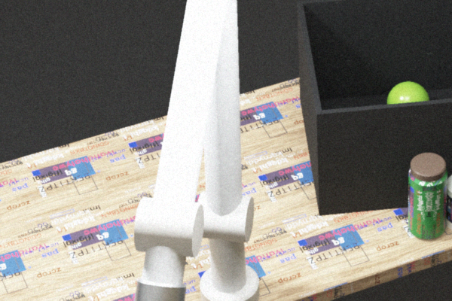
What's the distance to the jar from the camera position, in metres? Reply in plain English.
I'd estimate 3.03 metres.

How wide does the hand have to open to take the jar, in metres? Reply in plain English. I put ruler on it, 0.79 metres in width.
0.79 metres can't be right. It looks like about 0.06 metres.

